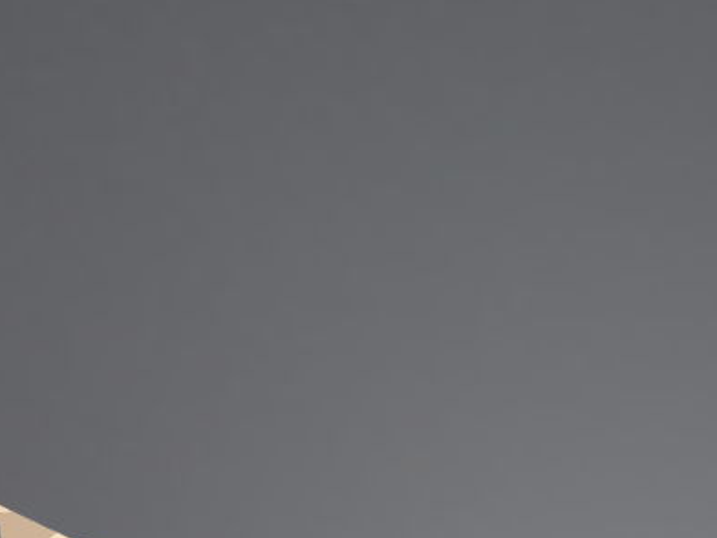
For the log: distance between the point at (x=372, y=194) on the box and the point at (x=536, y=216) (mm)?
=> 26 mm.
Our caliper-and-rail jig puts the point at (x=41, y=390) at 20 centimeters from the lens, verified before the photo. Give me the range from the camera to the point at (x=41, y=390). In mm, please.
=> 200 mm.
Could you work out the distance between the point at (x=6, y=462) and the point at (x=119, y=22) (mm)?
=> 82 mm.
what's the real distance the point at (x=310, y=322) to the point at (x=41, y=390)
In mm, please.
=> 48 mm.
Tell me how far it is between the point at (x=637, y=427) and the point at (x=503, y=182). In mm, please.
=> 51 mm.
